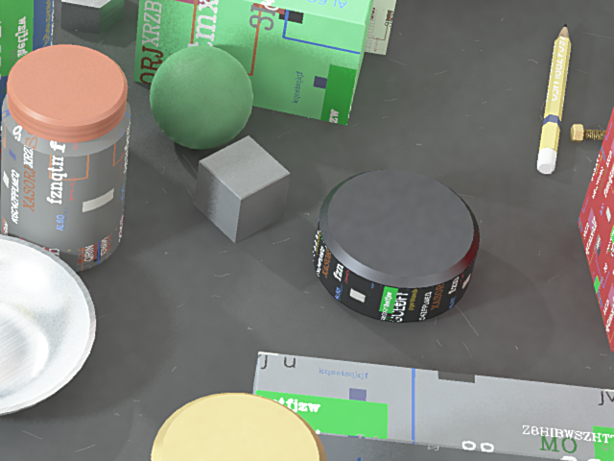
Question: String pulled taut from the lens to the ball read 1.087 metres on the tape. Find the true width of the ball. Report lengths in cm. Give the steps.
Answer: Distance: about 108.7 cm (from the question)
Opposite edges: (165, 61), (237, 133)
Apparent size = sqrt((237 - 165)^2 + (133 - 61)^2) = 102 px
Focal length: about 2000 px
Actual size = distance * apparent size / focal length = 108.7 * 102 / 2000 = 5.5 cm
